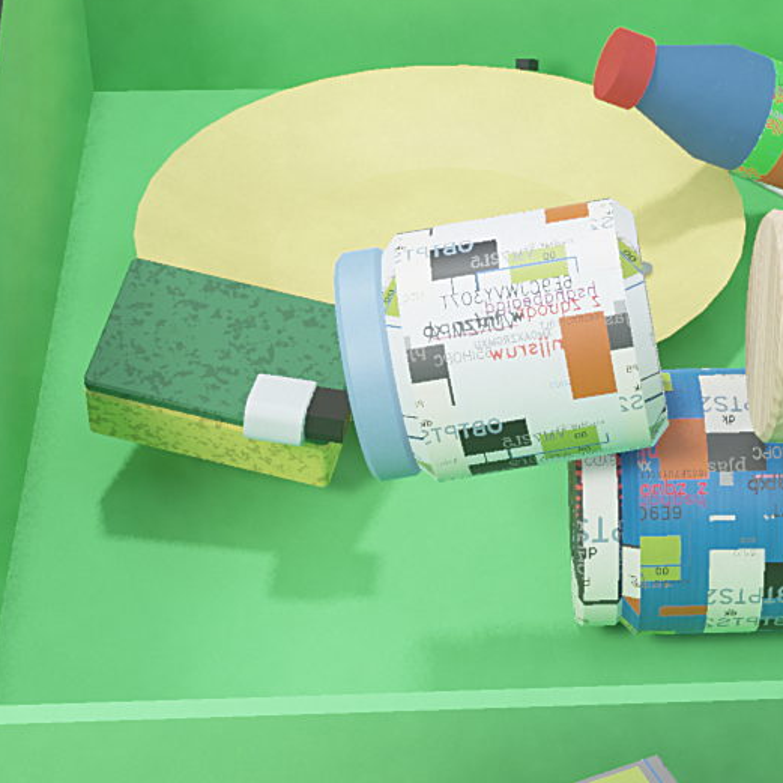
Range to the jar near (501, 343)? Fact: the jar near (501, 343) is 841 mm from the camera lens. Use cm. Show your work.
Distance = 84.1 cm (given)
There's nothing to calculate: the depth is 84.1 cm.
